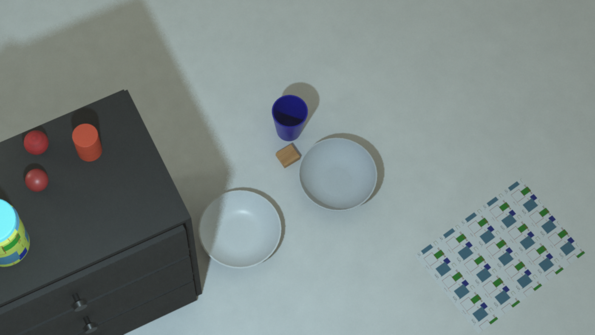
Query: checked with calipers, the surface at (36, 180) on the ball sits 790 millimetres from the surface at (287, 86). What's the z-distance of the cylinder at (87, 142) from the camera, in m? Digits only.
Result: 2.15
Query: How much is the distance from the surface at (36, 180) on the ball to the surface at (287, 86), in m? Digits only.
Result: 0.79
